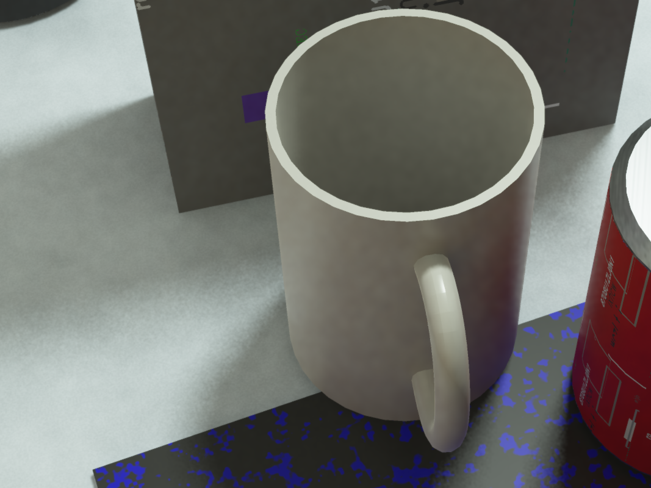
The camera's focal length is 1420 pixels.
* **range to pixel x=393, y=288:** 16.1 in.
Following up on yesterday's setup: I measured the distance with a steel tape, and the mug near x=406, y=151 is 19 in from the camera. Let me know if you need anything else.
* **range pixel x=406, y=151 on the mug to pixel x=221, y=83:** 2.6 in.
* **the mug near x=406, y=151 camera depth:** 19 in.
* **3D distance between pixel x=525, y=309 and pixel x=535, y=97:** 4.6 in.
